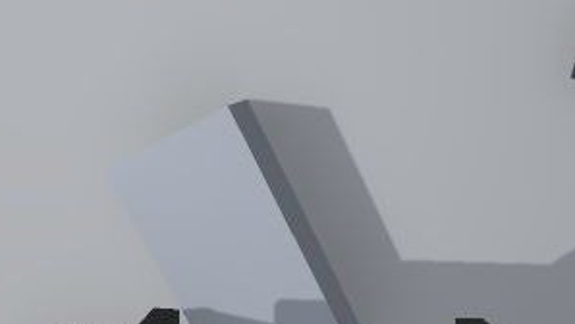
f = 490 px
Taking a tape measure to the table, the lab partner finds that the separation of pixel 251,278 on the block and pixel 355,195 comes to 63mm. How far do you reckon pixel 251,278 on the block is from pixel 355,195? 63mm
